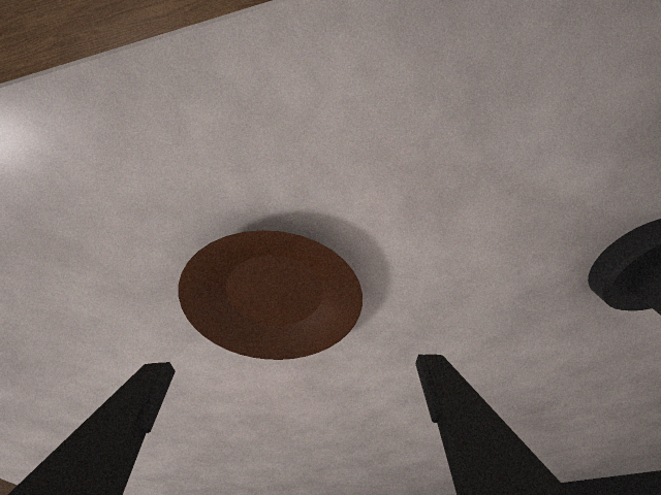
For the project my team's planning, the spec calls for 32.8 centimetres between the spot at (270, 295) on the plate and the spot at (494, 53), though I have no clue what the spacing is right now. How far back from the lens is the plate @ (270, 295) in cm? 25.6 centimetres
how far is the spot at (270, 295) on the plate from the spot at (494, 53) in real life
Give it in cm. 22.8 centimetres
